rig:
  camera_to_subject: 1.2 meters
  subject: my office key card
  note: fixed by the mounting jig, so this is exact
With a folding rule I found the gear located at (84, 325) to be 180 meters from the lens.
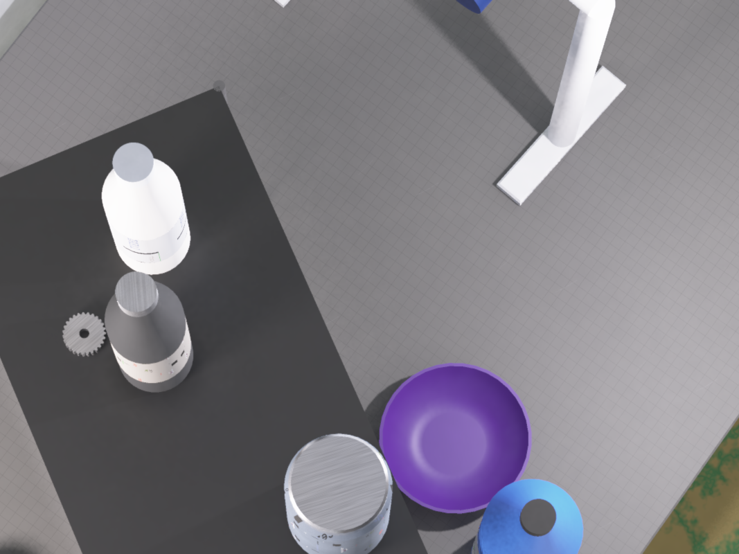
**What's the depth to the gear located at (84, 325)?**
Roughly 2.28 meters. The 180 meters figure must have the wrong number or unit.

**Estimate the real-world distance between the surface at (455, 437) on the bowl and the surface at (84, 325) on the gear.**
0.56 meters

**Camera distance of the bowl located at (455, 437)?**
2.73 meters

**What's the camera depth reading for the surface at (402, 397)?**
2.71 meters

